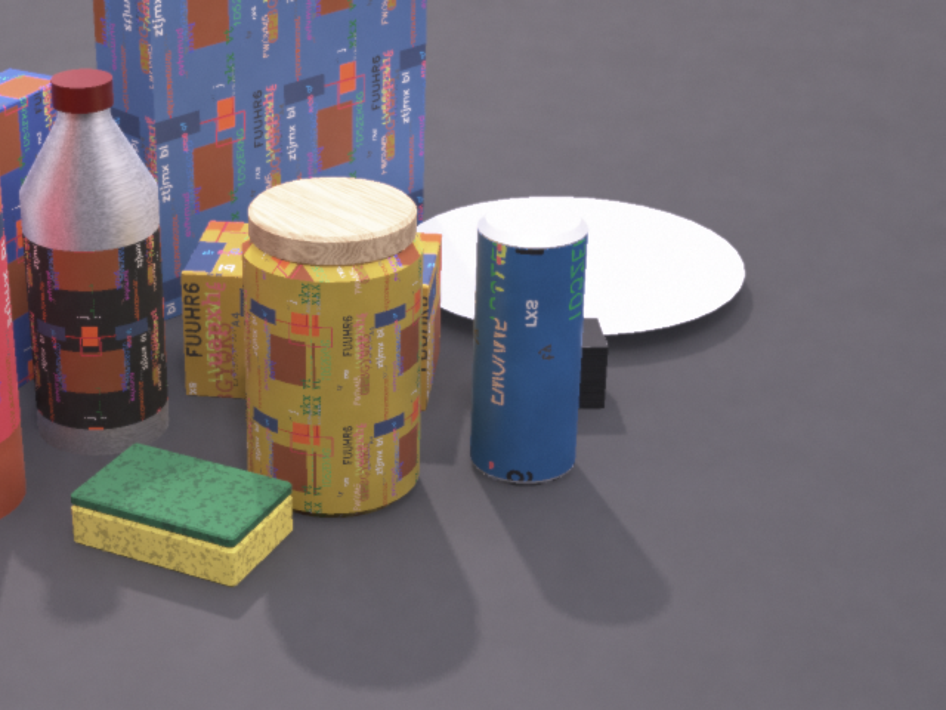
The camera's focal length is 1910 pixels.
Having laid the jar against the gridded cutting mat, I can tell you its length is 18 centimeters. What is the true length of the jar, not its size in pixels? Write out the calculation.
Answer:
Real span ≈ 18.0 cm, as given
There's nothing to calculate: the length is 18.0 cm.
